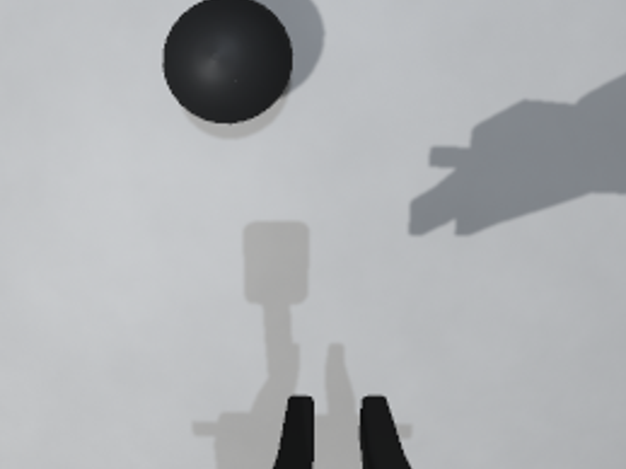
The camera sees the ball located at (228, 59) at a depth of 9.1 inches.
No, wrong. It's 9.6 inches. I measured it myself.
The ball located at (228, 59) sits 9.6 inches from the camera.
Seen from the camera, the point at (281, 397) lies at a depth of 14.8 inches.
